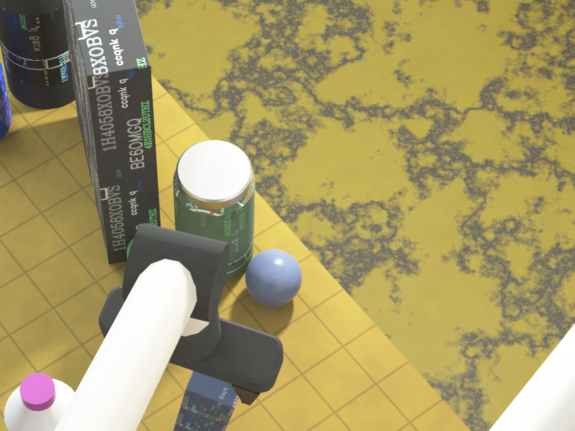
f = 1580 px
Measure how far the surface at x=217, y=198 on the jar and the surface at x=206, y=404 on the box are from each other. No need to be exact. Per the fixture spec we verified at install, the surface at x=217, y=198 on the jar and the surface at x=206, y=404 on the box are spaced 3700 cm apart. I think there's been a mix-up: it looks like 25 cm, not 3700 cm.
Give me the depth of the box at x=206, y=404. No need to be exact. 128 cm
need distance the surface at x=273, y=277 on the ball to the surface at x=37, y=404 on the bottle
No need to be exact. 29 cm
